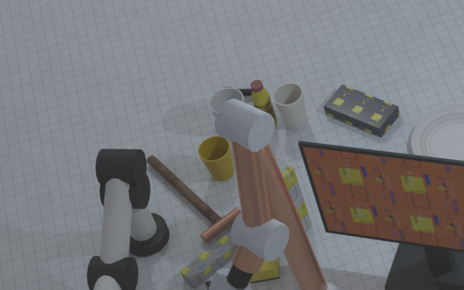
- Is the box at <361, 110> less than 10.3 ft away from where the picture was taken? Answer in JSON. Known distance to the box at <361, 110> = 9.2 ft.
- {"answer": true}
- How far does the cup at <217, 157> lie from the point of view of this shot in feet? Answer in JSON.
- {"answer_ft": 9.3}
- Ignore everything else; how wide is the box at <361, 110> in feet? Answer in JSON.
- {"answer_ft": 0.2}
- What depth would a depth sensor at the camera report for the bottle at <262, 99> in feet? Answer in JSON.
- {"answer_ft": 9.2}
